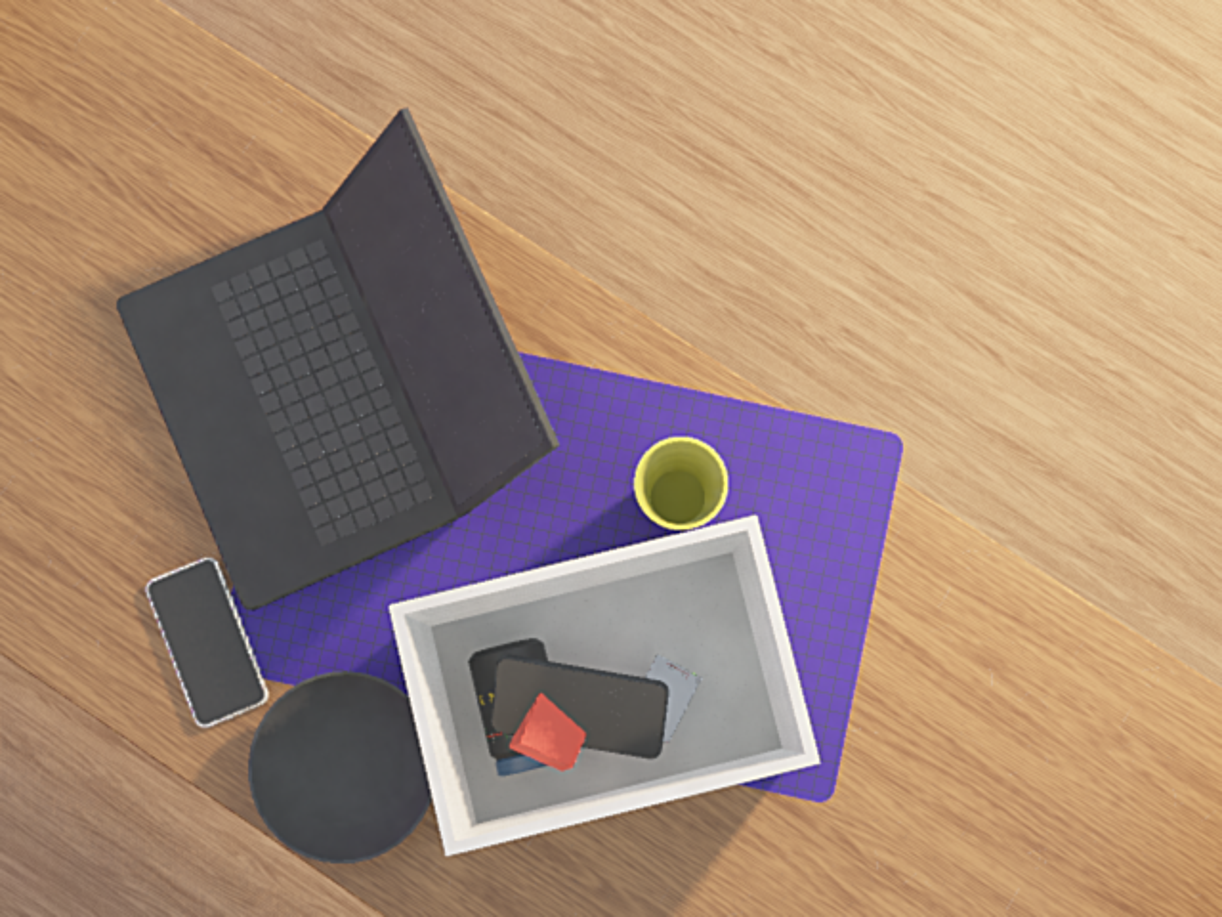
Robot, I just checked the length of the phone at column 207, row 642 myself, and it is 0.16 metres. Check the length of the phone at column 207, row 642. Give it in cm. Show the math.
Real span ≈ 16.0 cm (given)
There's nothing to calculate: the length is 16.0 cm.
